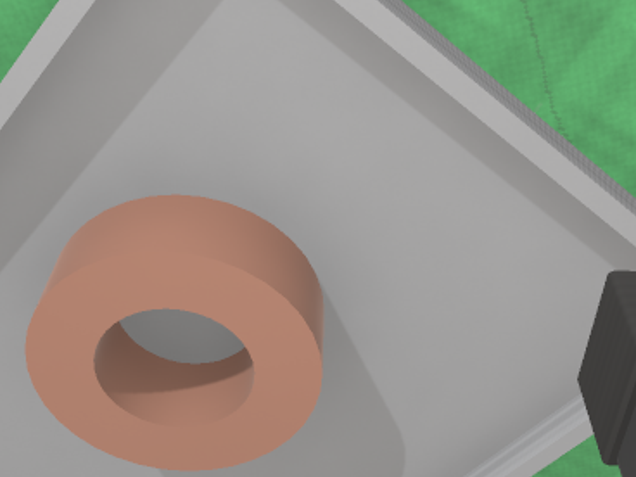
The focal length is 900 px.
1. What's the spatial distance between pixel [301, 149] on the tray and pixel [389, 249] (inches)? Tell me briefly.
Roughly 1.2 inches.
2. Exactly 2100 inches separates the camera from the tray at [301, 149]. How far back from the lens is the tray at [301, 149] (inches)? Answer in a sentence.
Roughly 6.8 inches. The 2100 inches figure must have the wrong number or unit.
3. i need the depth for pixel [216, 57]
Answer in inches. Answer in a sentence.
The depth is 6.3 inches.
